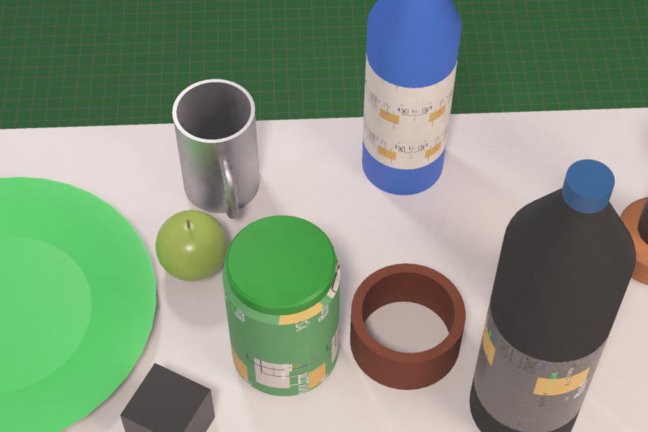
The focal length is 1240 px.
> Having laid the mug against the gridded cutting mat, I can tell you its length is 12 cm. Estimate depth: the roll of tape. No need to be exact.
104 cm
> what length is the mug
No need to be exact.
12 cm
